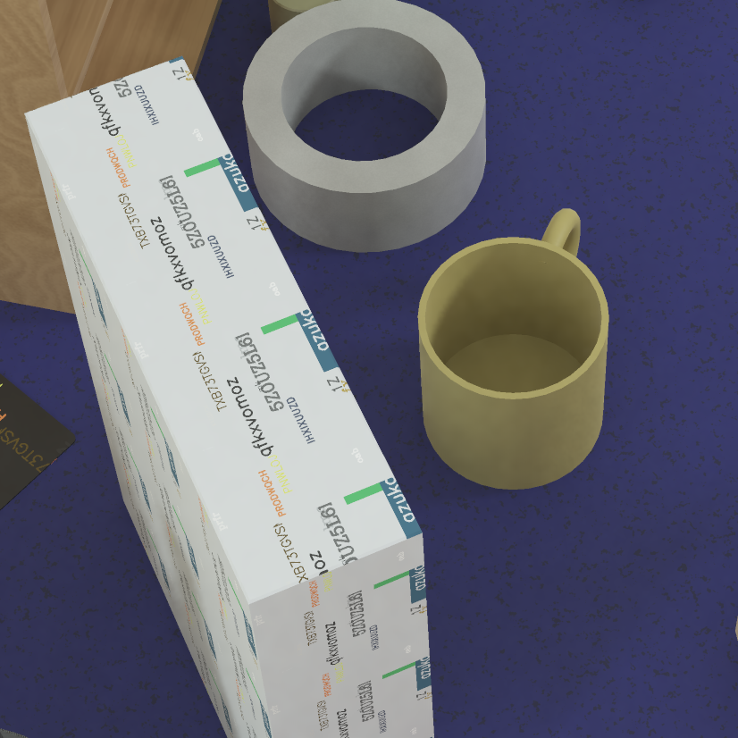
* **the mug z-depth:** 119.9 cm
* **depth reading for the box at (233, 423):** 85.6 cm
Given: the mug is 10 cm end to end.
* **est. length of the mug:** 10 cm
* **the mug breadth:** 7.1 cm
